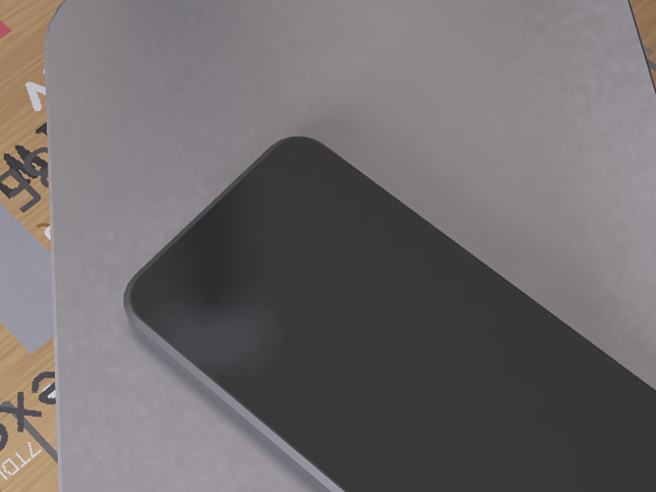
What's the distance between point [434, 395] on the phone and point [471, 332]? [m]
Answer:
0.019 m
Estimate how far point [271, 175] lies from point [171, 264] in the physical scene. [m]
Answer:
0.036 m
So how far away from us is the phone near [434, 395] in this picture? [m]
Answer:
0.312 m
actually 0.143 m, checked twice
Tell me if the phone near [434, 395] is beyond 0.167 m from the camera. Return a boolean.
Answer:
False
